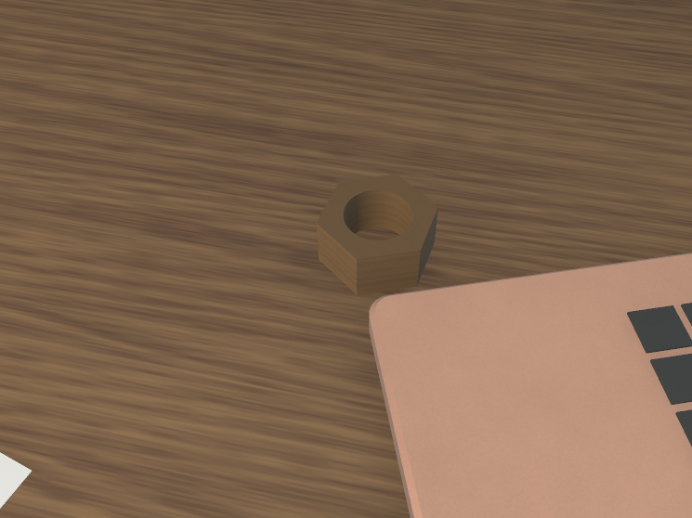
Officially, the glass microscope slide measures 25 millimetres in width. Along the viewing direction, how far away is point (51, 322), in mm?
It's roughly 273 millimetres from the lens.
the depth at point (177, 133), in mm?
Around 338 millimetres.
